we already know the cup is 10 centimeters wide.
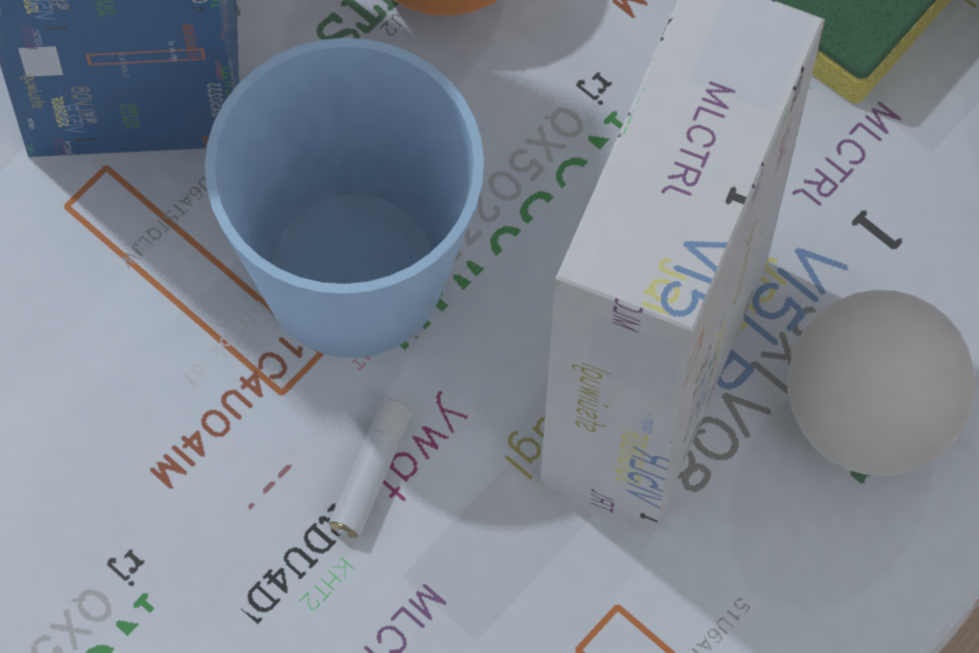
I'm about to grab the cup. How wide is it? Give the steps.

Real size ≈ 10.0 cm (your figure)
No estimate is needed, so the answer is 10.0 cm.
